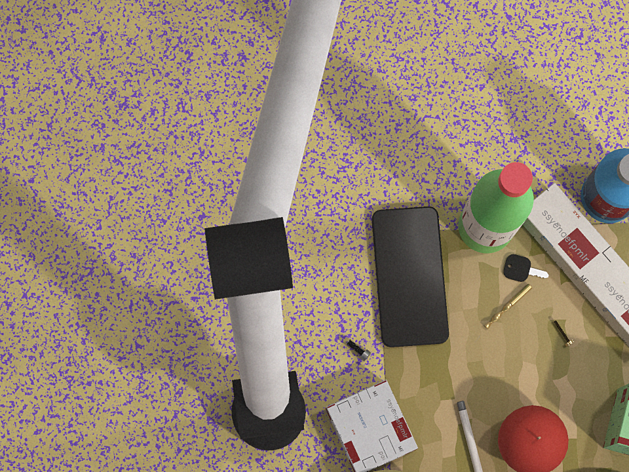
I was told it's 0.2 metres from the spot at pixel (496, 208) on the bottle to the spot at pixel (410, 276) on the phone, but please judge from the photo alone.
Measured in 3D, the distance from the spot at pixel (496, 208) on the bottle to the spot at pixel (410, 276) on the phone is 0.18 metres.
